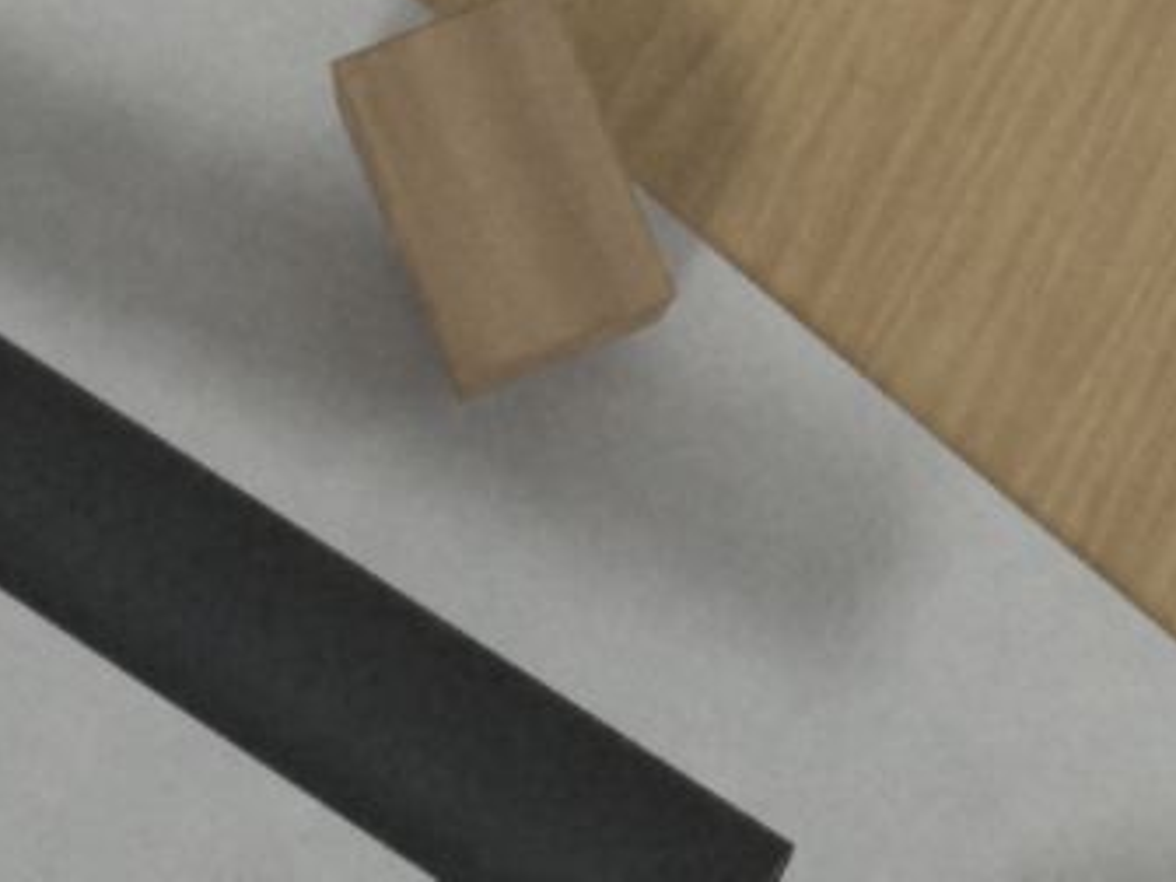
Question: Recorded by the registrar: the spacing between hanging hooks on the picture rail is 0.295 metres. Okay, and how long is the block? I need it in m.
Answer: 0.04 metres

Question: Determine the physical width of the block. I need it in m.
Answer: 0.026 metres

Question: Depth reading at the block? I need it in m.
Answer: 0.385 metres

